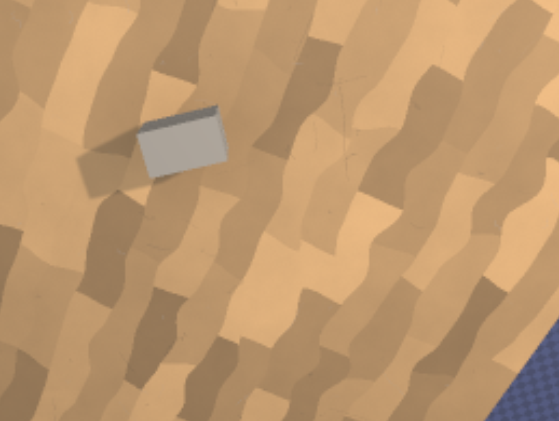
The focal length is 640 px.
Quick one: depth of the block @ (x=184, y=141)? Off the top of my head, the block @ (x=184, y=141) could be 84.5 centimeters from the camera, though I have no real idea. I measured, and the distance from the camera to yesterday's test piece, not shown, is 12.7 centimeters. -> 36.4 centimeters
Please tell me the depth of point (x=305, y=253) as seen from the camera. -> 42.6 centimeters
